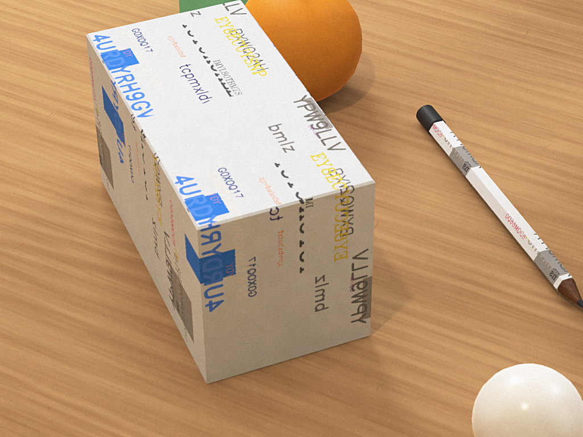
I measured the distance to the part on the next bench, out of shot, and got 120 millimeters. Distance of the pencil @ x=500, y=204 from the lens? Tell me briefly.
The pencil @ x=500, y=204 sits about 654 millimeters away.

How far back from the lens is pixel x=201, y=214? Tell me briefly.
541 millimeters, roughly.

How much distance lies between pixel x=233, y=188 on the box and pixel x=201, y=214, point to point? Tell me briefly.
18 millimeters or so.

